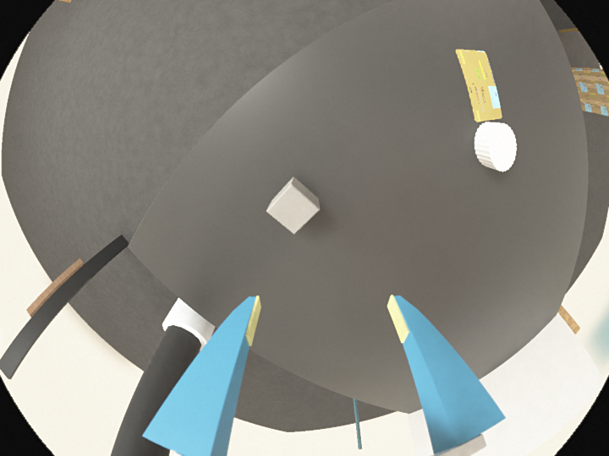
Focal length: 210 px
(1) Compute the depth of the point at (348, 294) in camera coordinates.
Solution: 26 cm
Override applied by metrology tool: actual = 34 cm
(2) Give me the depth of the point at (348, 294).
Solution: 34 cm
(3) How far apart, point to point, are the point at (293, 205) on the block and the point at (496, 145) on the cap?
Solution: 30 cm
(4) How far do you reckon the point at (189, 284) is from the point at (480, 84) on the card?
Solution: 59 cm
